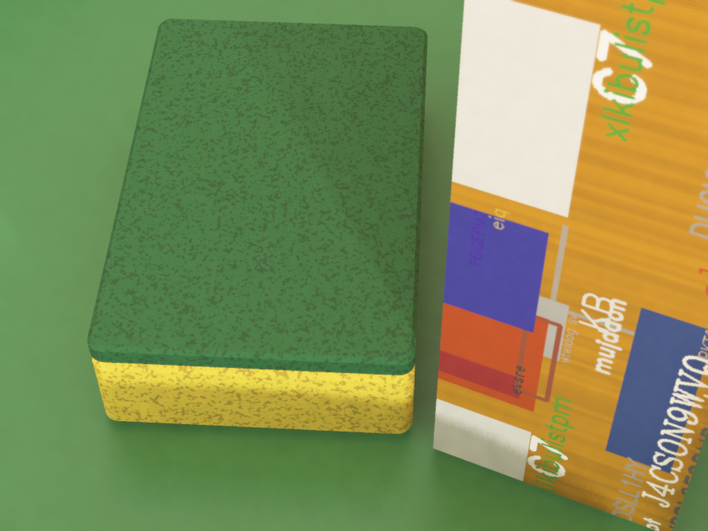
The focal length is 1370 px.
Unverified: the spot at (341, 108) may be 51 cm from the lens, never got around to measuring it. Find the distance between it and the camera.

It's 35.2 cm away.

